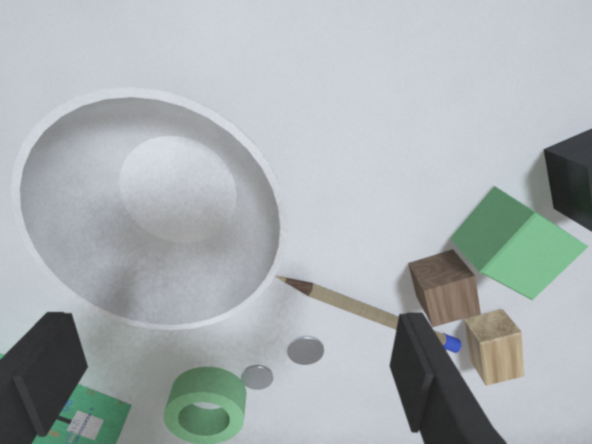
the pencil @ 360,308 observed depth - 0.205 metres.
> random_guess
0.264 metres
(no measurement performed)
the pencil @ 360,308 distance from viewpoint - 0.205 metres.
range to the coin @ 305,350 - 0.226 metres.
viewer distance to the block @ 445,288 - 0.18 metres.
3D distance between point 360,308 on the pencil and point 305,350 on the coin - 0.049 metres.
